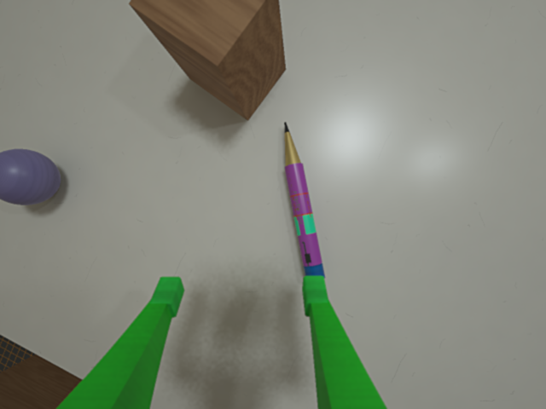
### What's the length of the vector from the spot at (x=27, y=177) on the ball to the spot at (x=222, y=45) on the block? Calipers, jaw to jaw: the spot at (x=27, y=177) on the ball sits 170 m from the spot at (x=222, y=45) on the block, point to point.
It looks closer to 170 mm, so I'd double-check that 170 m.

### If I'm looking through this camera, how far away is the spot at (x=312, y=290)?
122 mm

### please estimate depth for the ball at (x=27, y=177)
186 mm

